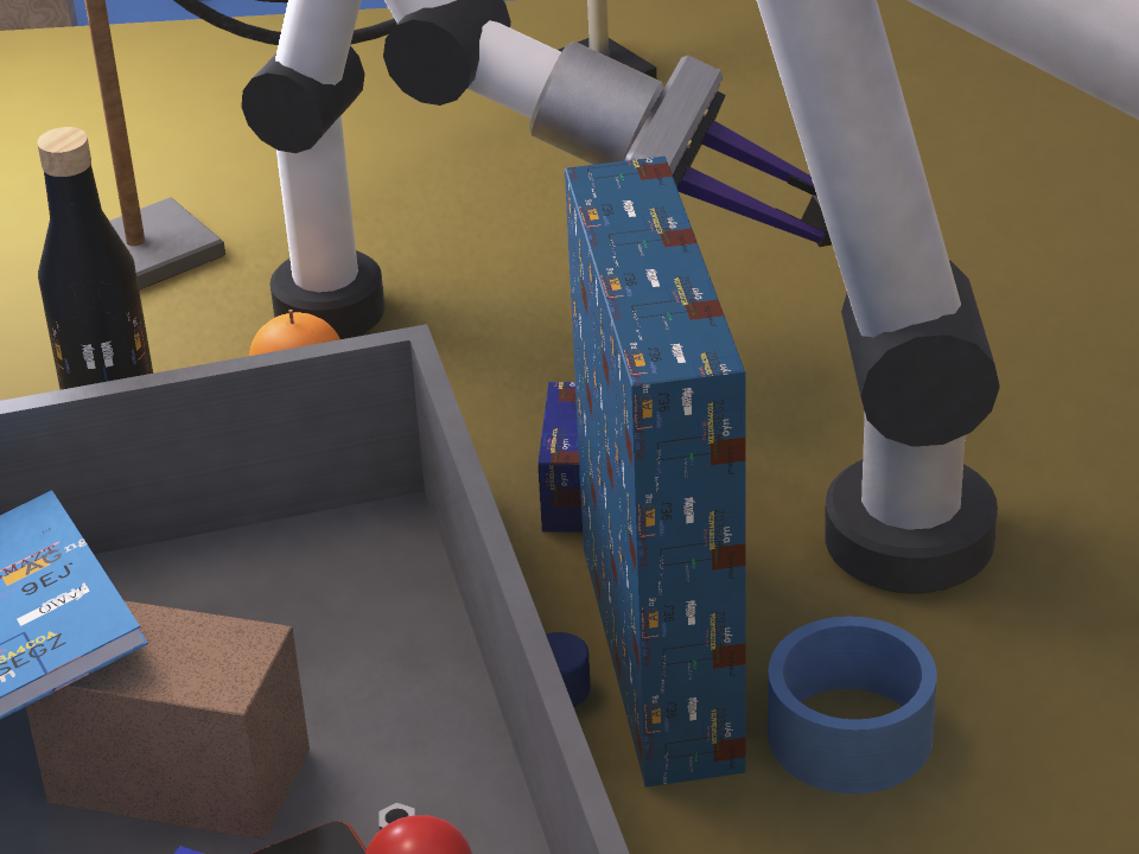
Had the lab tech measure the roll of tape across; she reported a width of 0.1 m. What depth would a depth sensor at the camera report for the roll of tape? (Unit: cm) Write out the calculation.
Actual span = 10.0 cm (as stated)
Endpoints: (768, 705), (934, 705)
Span in the image = 934 - 768 = 166 px
Focal length: about 2580 px
Depth = focal length * actual span / span in the image = 2580 * 10.0 / 166 = 155.4 cm
